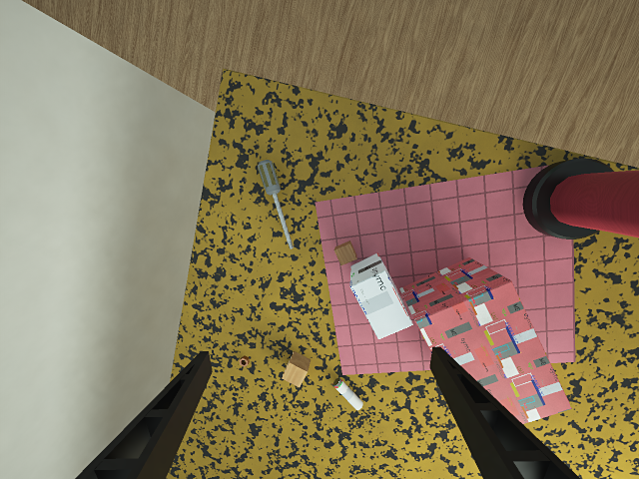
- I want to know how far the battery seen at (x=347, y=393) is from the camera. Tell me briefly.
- Its depth is about 383 millimetres.
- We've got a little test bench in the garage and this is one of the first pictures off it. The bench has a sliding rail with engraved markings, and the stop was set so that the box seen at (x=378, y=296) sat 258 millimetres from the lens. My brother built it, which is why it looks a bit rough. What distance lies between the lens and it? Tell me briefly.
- The camera is 258 millimetres from the box seen at (x=378, y=296).
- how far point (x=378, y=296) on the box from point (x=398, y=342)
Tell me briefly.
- 126 millimetres
